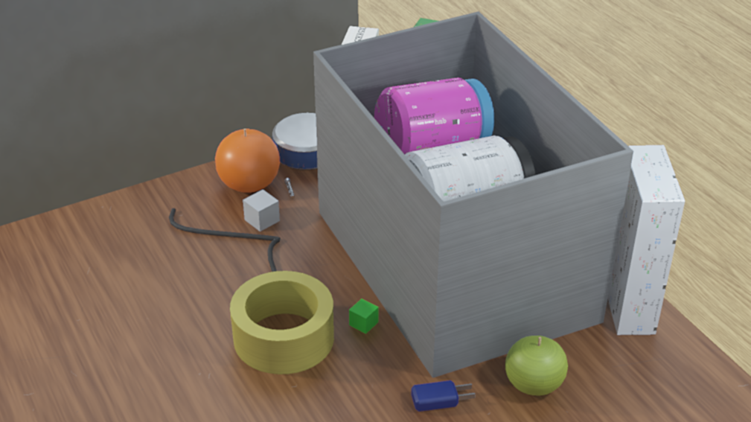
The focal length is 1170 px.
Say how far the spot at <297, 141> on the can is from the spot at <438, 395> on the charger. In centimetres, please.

44.1 cm

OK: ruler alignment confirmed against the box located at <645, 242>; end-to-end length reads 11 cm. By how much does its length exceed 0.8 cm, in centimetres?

10.2 cm

